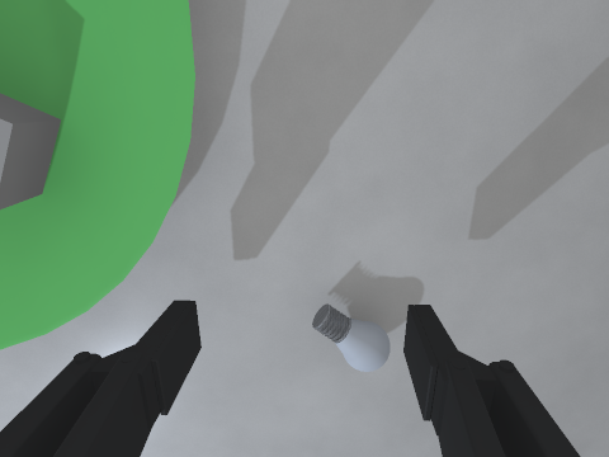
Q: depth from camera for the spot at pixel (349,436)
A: 0.221 meters.
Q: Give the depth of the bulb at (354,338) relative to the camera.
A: 0.174 meters.
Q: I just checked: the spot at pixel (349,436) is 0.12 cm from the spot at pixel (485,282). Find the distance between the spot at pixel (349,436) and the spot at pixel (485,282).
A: I think there's been a mix-up: it looks like 0.123 meters, not 0.12 cm.
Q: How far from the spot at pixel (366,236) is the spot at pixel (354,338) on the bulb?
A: 0.049 meters.
